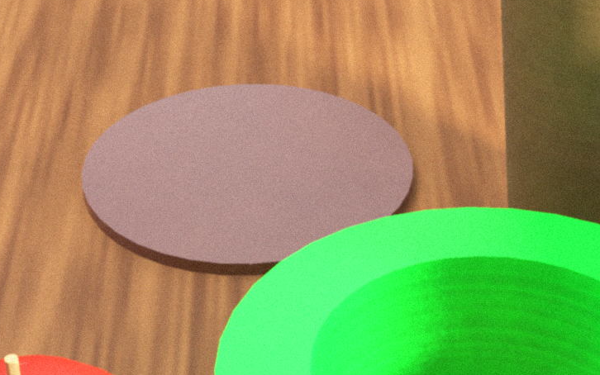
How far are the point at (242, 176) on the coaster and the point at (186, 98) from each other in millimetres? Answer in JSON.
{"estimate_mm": 49}
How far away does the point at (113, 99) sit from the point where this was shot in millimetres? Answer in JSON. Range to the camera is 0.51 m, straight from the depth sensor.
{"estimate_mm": 510}
